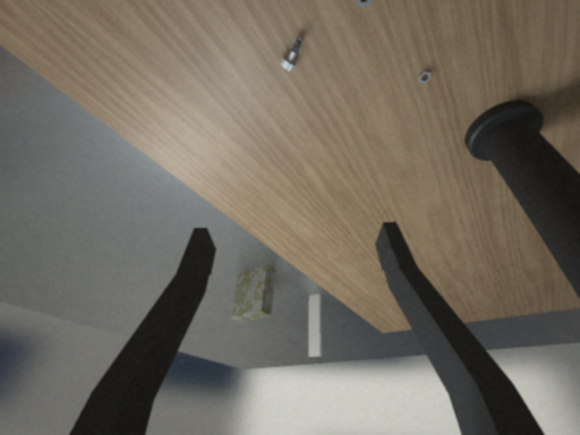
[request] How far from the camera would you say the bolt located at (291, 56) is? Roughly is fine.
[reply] The z-distance from the camera to the bolt located at (291, 56) is 32 cm.
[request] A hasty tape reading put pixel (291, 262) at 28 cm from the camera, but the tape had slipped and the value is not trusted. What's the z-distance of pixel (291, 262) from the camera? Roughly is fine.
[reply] Seen from the camera, pixel (291, 262) lies at a depth of 72 cm.
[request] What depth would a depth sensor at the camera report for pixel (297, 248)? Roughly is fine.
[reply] Pixel (297, 248) is at a depth of 67 cm.
